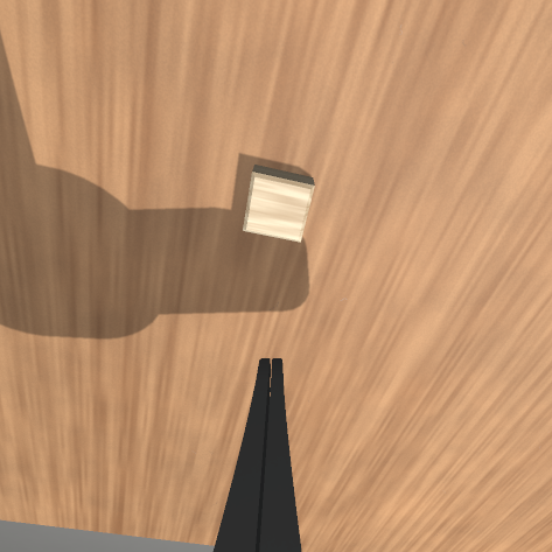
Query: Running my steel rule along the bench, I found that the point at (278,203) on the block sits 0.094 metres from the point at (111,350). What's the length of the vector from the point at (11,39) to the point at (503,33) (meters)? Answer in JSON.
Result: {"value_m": 0.126}
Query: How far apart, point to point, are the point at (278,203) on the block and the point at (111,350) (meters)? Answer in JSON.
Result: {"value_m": 0.094}
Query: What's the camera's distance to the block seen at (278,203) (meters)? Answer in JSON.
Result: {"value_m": 0.106}
